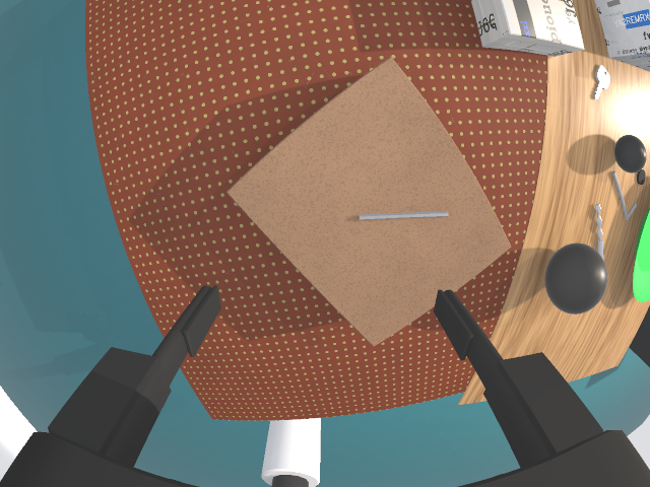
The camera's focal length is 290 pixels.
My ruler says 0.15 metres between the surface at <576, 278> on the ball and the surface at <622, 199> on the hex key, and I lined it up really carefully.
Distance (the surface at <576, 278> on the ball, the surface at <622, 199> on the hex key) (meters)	0.15
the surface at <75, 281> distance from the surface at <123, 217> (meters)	1.264
